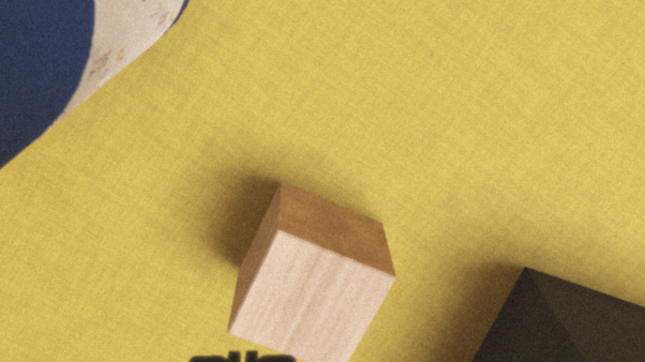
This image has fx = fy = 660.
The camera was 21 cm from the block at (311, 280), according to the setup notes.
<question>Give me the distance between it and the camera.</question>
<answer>Depth: 21 cm.</answer>
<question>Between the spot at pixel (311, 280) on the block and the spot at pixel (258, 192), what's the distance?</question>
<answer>Straight line: 5 cm.</answer>
